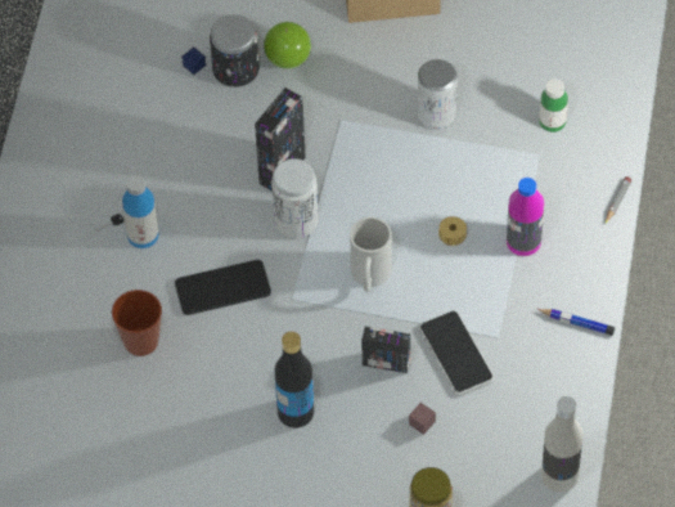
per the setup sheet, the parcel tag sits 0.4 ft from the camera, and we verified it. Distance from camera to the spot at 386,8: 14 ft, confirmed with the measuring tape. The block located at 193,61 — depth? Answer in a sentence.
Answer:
It's 13.9 ft away.
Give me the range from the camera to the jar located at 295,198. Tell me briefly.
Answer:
13.1 ft.
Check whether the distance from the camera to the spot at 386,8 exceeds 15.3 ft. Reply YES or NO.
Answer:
NO
